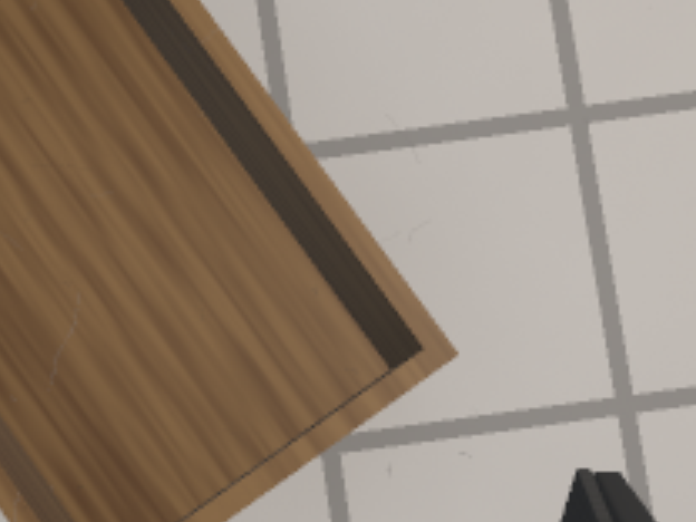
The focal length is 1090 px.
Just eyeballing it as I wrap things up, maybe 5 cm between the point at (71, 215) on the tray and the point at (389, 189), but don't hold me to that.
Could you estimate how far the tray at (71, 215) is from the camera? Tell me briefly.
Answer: 20.9 cm or so.
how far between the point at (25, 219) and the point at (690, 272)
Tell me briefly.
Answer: approx 13 cm
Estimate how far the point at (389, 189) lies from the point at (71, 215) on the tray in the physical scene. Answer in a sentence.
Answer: They're about 6.2 cm apart.
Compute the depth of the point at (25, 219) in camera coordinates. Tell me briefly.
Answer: 20.7 cm or so.
